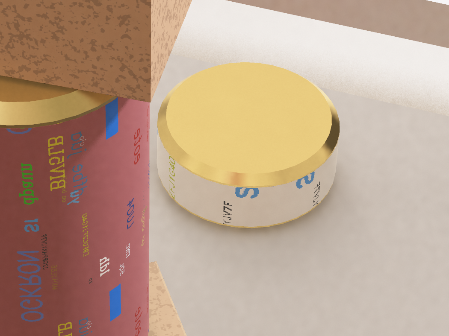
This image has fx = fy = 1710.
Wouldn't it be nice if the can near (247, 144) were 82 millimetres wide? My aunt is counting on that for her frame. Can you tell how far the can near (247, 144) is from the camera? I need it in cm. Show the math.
True span ≈ 8.3 cm
Edge pixels: (157, 145), (338, 145)
Span in pixels = 338 - 157 = 181 px
Depth = focal length · true span / span in pixels = 1710 · 8.3 / 181 = 78.4 cm
